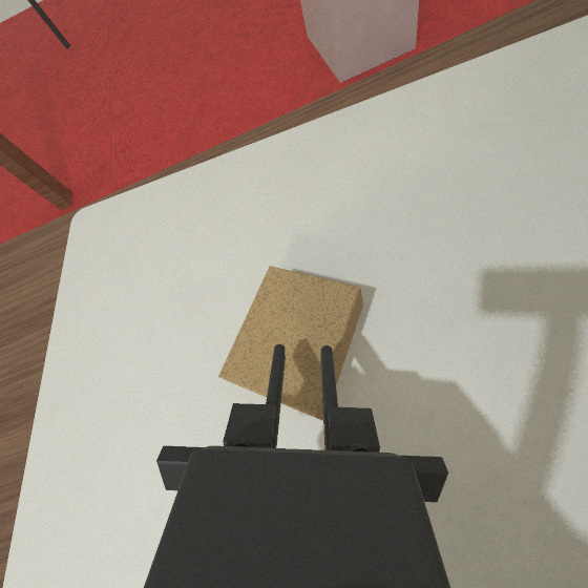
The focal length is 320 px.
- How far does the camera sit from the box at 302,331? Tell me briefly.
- Somewhere near 17.4 cm.
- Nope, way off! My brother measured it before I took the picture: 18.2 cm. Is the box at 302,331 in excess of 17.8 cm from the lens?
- yes
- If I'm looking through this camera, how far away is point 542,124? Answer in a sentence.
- That's 23.3 cm.
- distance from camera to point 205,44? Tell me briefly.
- 192.1 cm.
